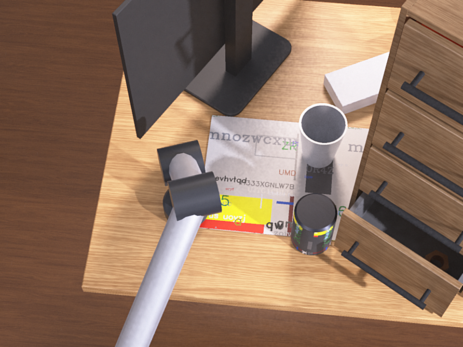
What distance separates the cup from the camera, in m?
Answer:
1.6
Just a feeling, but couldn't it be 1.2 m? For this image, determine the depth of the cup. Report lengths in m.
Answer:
1.6
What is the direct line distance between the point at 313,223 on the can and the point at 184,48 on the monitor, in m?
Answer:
0.4
